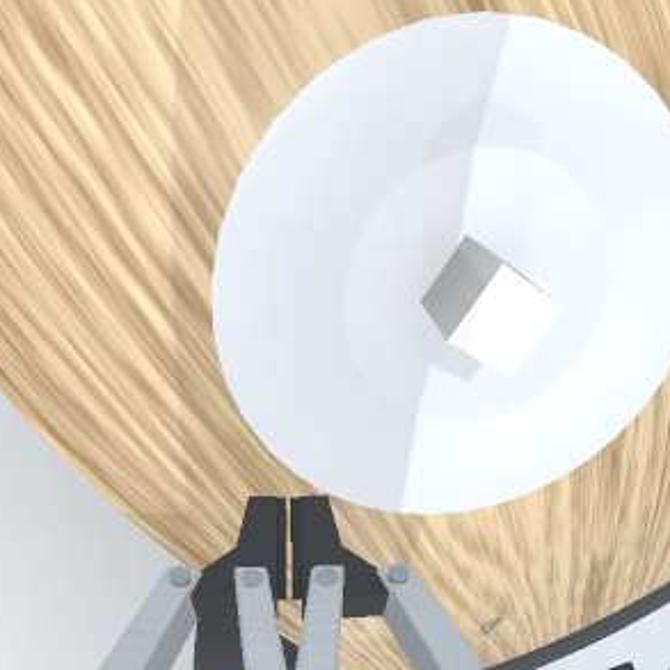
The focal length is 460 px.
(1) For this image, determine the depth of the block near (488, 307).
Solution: 0.135 meters.
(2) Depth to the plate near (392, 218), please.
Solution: 0.149 meters.
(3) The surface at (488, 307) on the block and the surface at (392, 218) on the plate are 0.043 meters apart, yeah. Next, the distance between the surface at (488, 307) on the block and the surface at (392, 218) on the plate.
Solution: 0.043 meters.
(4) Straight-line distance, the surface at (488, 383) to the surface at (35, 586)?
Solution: 0.518 meters.
